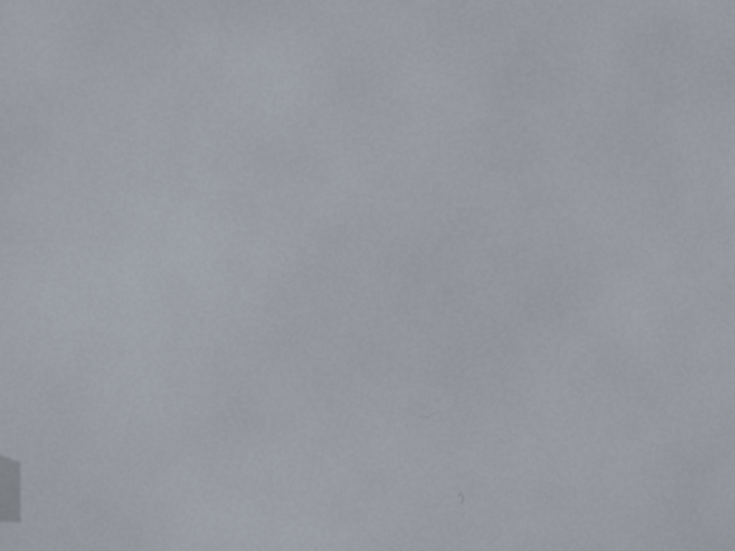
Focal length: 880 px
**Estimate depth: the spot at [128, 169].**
Around 16.1 cm.

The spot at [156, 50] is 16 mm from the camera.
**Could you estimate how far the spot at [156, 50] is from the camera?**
About 16.2 cm, going by the photo. Is 16 mm a typo?

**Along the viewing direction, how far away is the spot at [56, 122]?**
16.1 cm from the camera.

